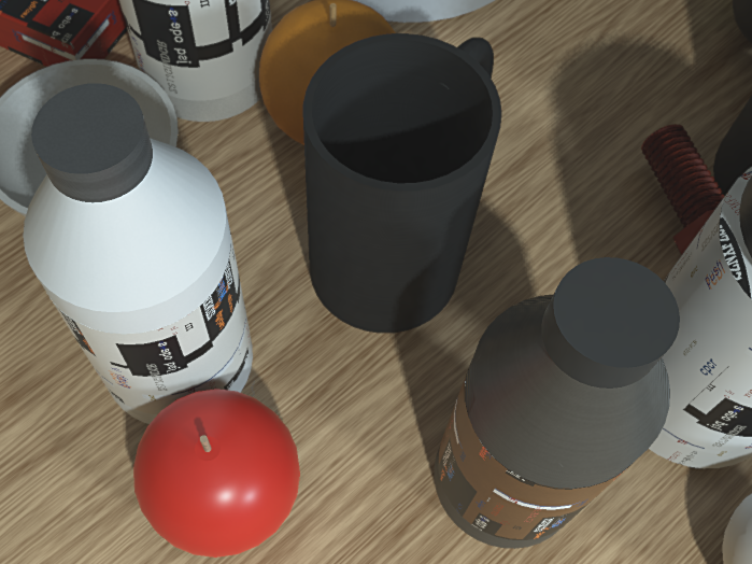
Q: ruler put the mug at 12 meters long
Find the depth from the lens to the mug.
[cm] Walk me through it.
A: 12 meters can't be right, so I'll go by the picture.
Physical size ≈ 11.9 cm
Edge pixels: (402, 33), (402, 330)
Size in the image = 330 − 33 = 297 px
Focal length ≈ 860 px
Depth = focal length × physical size ÷ size in the image = 860 × 11.9 ÷ 297 = 34.5 cm
